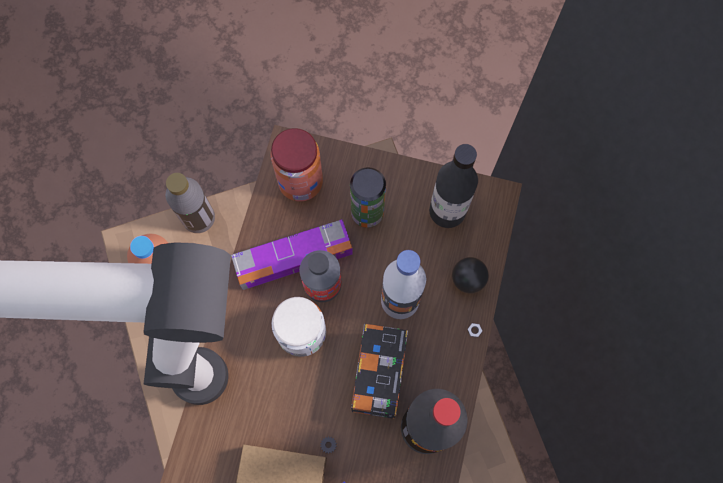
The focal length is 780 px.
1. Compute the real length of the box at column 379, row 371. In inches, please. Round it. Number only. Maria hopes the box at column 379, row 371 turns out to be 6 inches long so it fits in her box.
5
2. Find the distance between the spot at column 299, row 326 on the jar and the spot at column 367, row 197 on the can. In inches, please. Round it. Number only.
8
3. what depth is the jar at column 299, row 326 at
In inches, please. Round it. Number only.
44
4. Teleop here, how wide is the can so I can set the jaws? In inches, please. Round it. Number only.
2
